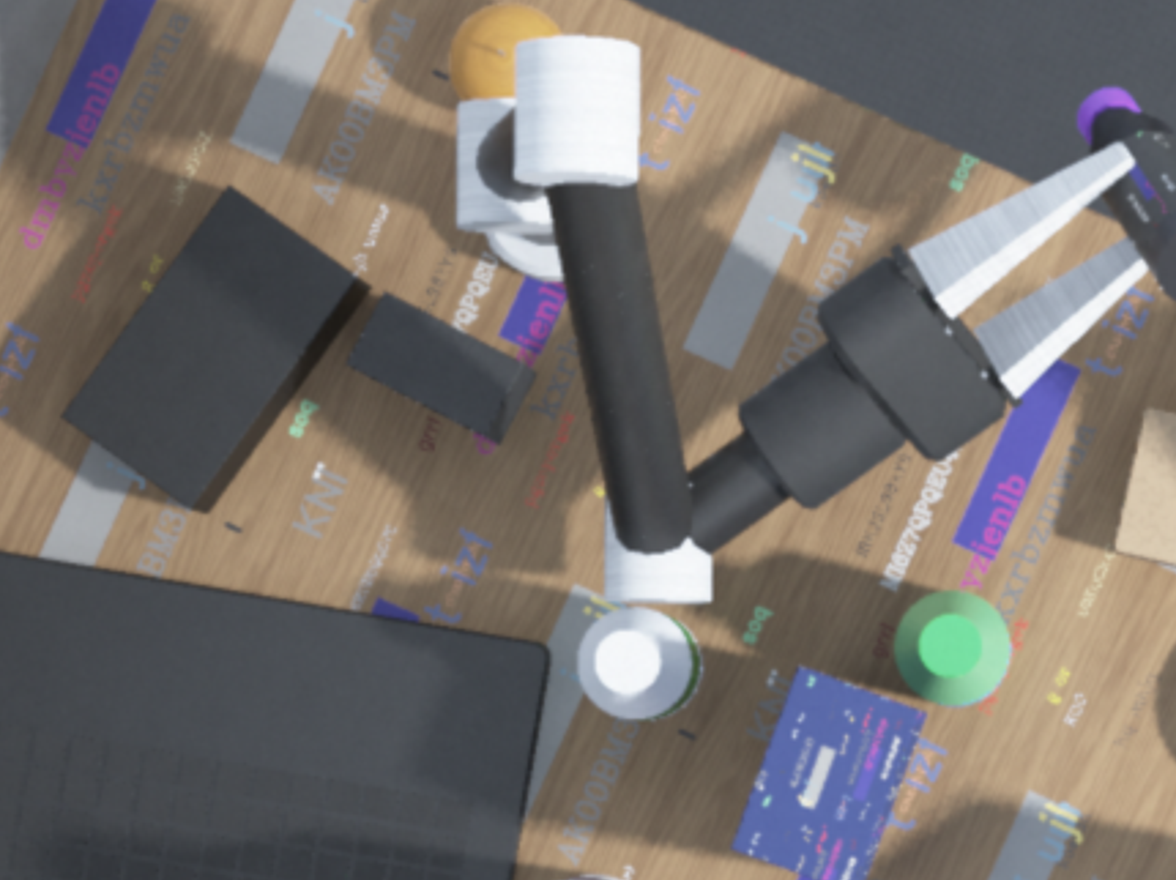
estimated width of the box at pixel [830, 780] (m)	0.06
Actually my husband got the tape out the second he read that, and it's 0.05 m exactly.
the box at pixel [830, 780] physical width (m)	0.05
